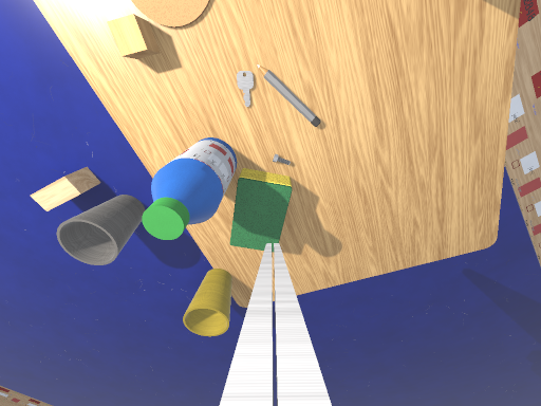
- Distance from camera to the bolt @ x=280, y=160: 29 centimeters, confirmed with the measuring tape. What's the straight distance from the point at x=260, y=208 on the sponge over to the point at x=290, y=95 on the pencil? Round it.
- 14 centimeters.
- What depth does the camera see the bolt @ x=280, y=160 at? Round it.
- 29 centimeters.
